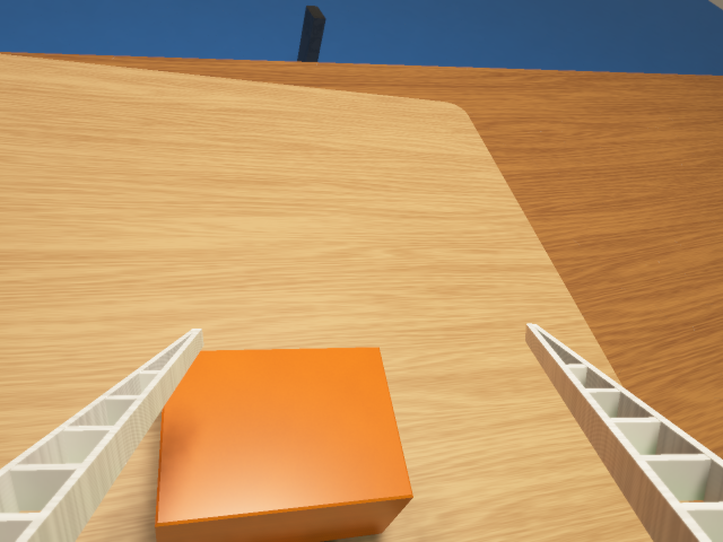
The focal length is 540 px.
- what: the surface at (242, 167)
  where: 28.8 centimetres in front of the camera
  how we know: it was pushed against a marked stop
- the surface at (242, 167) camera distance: 28.8 centimetres
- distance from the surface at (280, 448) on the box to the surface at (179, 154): 18.3 centimetres
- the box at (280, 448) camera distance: 15.7 centimetres
